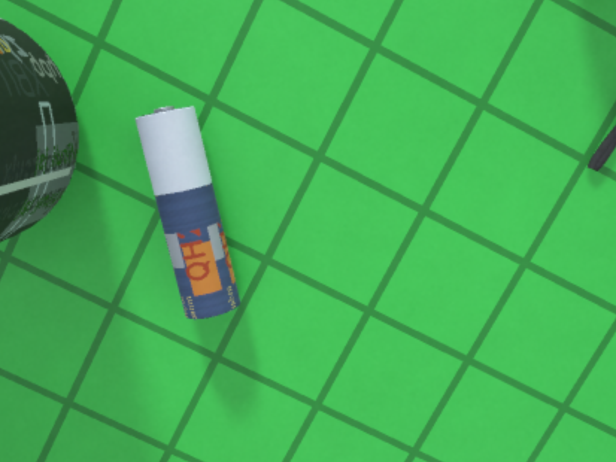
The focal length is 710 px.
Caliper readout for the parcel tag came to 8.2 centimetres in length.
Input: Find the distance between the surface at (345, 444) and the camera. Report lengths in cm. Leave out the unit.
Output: 25.1
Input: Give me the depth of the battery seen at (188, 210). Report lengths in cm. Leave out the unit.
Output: 21.9
